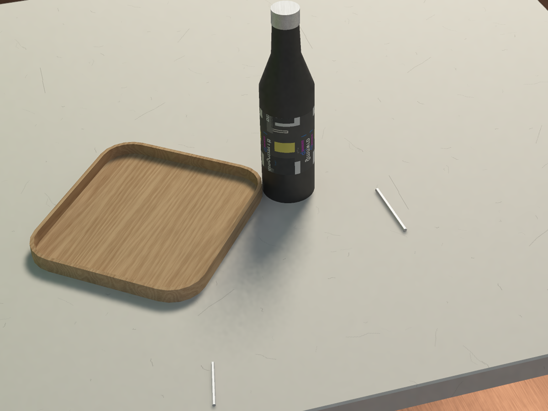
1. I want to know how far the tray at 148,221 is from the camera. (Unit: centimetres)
Roughly 123.3 centimetres.
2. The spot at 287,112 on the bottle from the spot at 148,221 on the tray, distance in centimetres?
Roughly 19.9 centimetres.
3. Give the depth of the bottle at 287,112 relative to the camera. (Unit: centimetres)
Roughly 118 centimetres.
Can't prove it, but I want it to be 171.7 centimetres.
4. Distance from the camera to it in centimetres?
Roughly 118 centimetres.
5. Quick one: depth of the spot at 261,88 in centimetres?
Roughly 118.4 centimetres.
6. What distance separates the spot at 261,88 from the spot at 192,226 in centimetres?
Roughly 17 centimetres.
